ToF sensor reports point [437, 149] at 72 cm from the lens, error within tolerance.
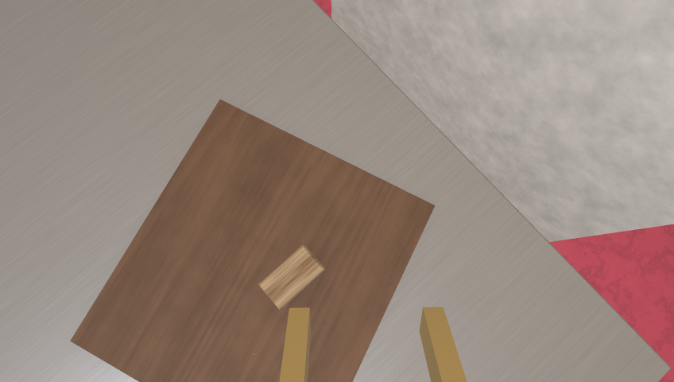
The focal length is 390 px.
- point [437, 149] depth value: 72 cm
